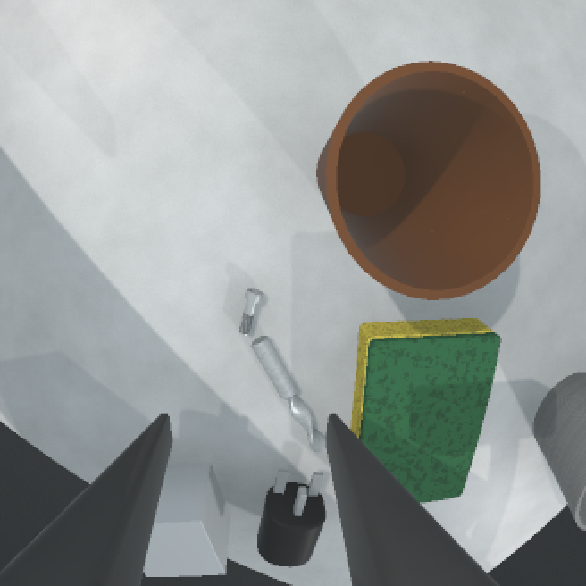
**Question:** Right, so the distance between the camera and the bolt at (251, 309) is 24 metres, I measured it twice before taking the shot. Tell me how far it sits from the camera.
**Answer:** I think there's been a mix-up: it looks like 0.217 metres, not 24 metres.

